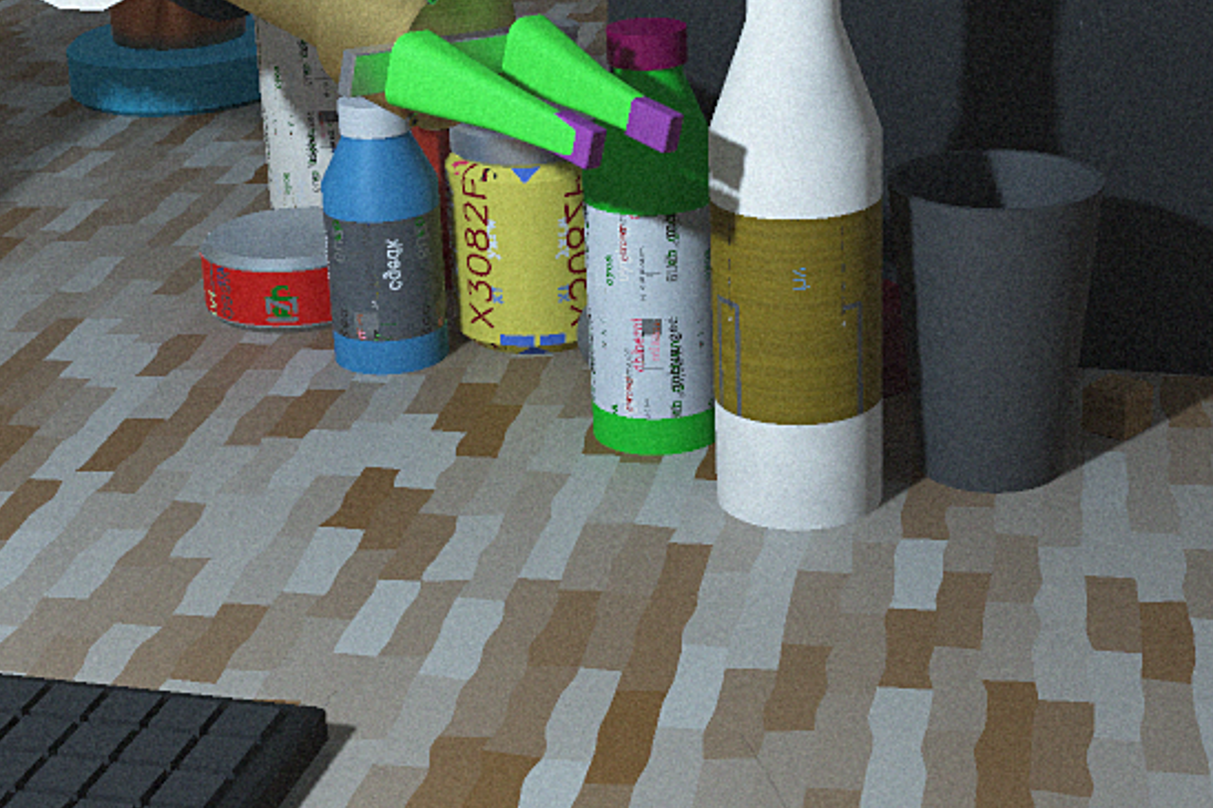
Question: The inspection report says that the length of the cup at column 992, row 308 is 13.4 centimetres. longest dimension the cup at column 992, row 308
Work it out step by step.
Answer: Actual size ~ 13.4 cm (from the question)
There's nothing to calculate: the length is 13.4 cm.
